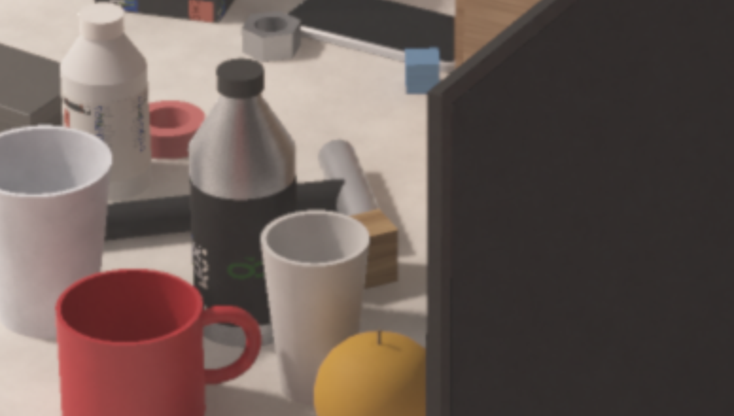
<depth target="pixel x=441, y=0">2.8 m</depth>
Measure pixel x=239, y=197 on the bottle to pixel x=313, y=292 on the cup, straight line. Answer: 0.1 m.
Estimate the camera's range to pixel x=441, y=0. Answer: 2.8 m.
